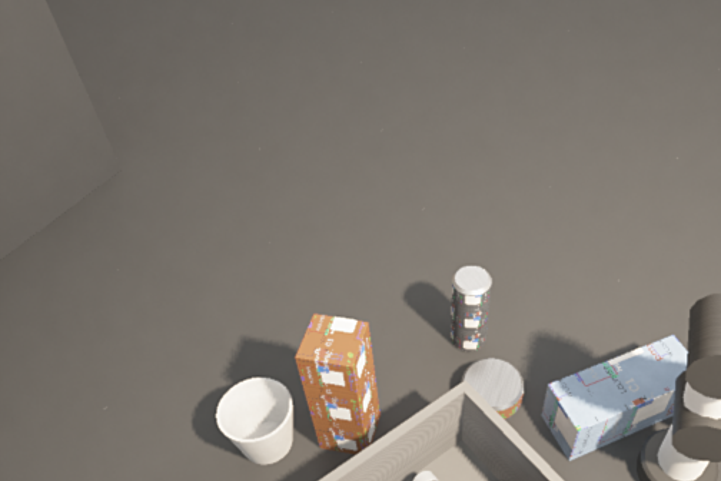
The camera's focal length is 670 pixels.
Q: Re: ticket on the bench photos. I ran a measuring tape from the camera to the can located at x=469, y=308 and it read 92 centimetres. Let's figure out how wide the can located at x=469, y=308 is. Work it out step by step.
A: Depth = 92.0 cm (as stated)
Edges: (453, 308), (488, 309)
Size in the image = √((488 − 453)² + (309 − 308)²) = 35 px
Real size = depth × size in the image ÷ focal length = 92.0 × 35 ÷ 670 = 4.8 cm
